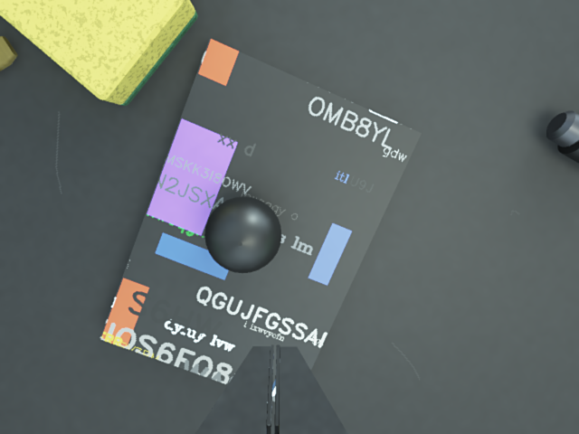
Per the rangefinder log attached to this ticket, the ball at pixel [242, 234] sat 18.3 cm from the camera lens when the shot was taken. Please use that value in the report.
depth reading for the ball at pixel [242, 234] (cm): 18.3
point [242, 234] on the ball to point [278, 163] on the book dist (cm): 5.3
